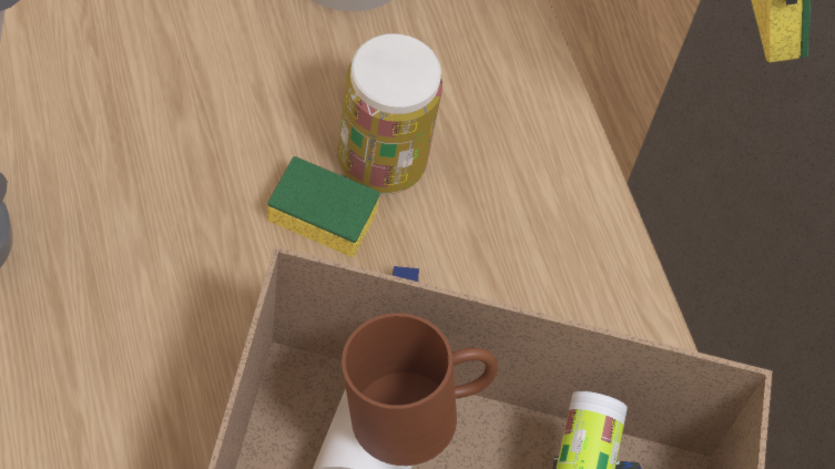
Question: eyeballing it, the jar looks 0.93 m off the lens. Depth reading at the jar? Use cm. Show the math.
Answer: True span ≈ 8.3 cm
Opposite edges: (343, 108), (434, 119)
Span in the image = √((434 - 343)² + (119 - 108)²) = 92 px
Focal length ≈ 1600 px
Depth = focal length × true span / span in the image = 1600 × 8.3 / 92 = 144.3 cm
